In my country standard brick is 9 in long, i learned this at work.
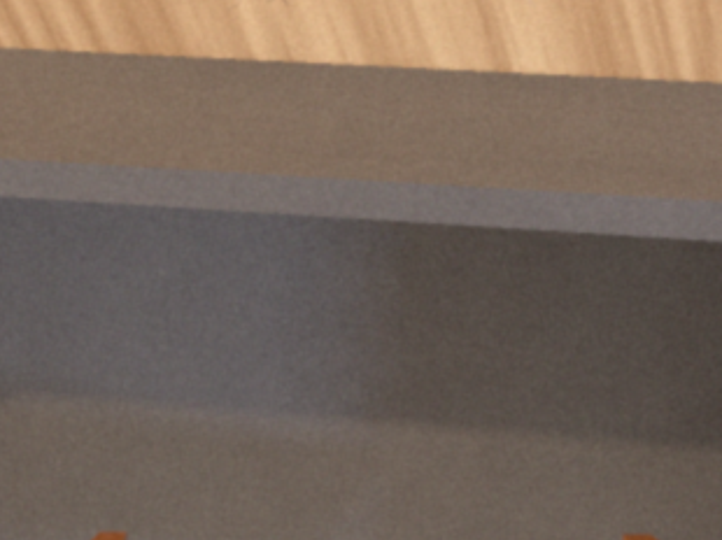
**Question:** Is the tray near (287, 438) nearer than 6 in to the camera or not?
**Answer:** Yep

